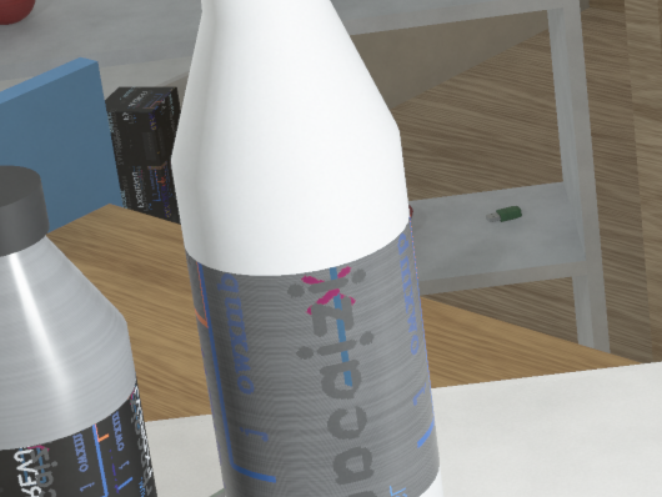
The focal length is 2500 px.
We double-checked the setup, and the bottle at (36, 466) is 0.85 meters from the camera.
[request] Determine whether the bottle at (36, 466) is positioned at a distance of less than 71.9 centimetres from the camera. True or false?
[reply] false
